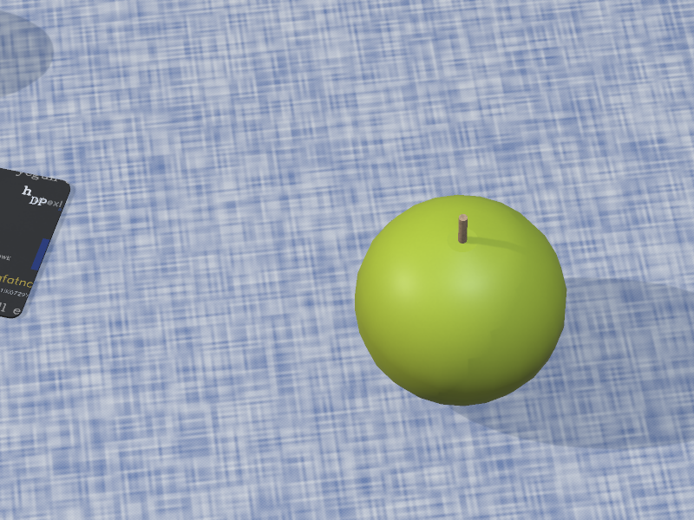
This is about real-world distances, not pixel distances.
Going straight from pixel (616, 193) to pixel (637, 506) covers 114 mm.
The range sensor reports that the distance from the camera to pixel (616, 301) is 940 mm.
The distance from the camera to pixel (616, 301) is 940 mm.
